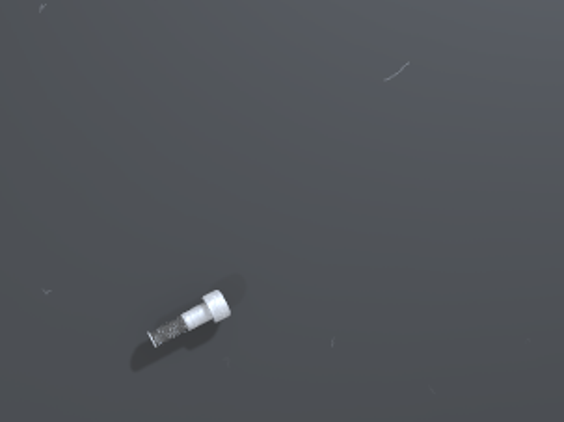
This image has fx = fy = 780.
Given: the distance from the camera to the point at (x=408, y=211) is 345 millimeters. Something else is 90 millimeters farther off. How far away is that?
435 millimeters.
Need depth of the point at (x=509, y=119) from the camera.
357 millimeters.
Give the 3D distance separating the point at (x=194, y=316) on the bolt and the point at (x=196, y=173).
60 millimeters.
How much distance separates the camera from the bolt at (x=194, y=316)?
313 millimeters.
